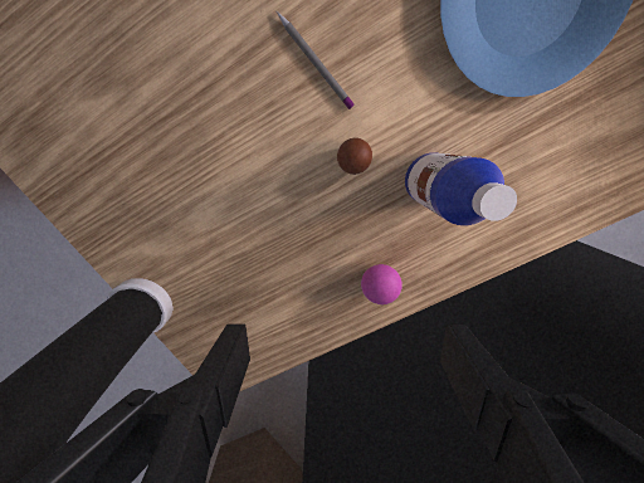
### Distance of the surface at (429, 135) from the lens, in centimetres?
35.6 centimeters

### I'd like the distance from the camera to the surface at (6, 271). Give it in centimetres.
132 centimeters

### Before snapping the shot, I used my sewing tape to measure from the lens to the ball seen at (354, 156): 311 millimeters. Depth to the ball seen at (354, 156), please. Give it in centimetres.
31.1 centimeters

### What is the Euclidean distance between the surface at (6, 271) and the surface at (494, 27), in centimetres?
192.3 centimeters

